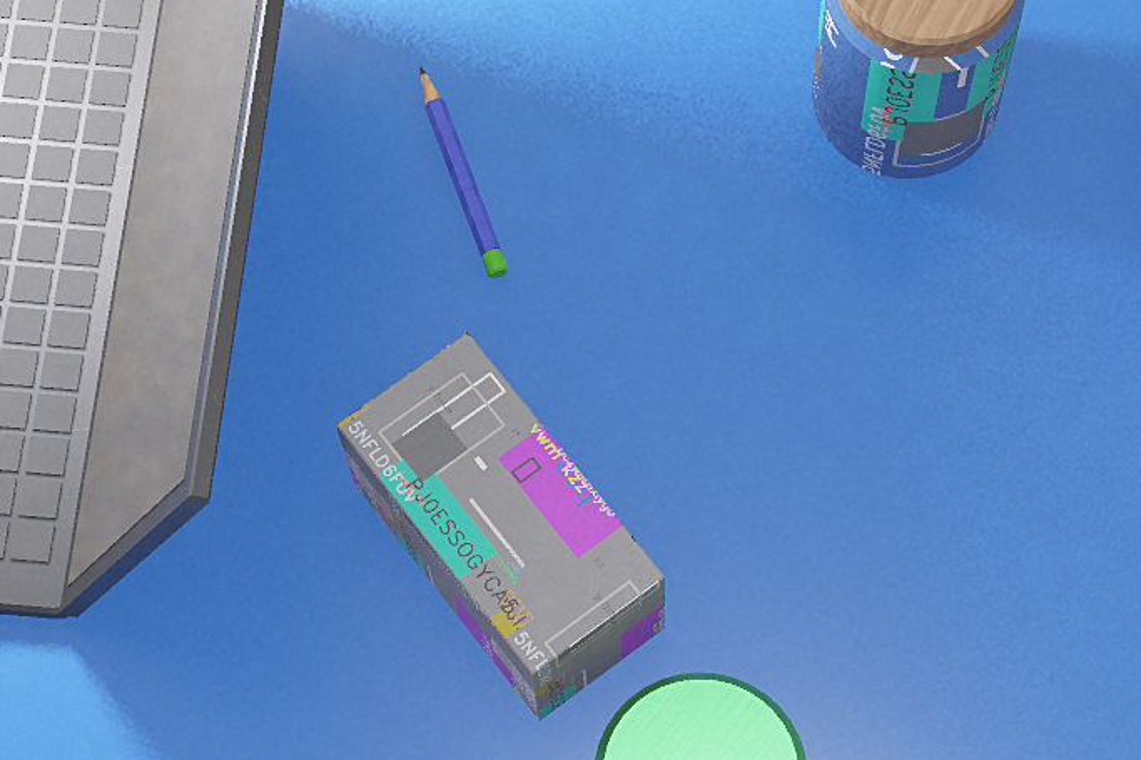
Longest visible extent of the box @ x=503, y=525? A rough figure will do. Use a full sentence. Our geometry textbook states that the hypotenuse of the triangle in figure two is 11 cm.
The true length of the box @ x=503, y=525, not its pixel size, is 14 cm.
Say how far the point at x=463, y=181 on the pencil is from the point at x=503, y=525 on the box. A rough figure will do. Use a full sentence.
The point at x=463, y=181 on the pencil and the point at x=503, y=525 on the box are 19 cm apart.
